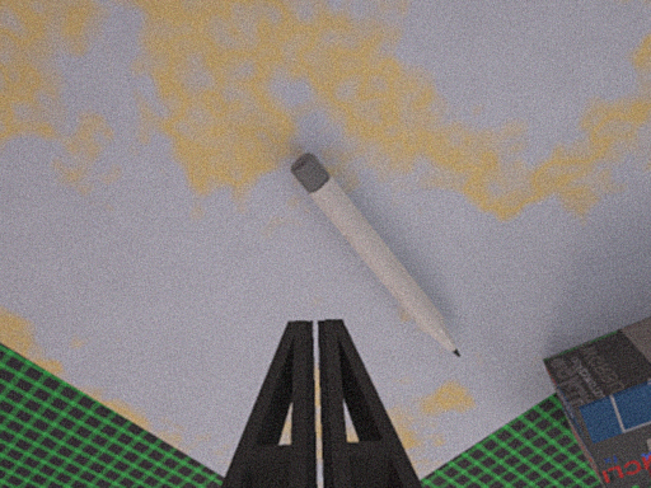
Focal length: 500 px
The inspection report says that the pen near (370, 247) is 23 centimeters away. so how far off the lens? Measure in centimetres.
23 cm from the camera.
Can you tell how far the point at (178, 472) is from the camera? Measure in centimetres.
That's 31.5 cm.
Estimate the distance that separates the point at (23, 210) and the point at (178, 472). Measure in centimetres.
Straight line: 18.6 cm.
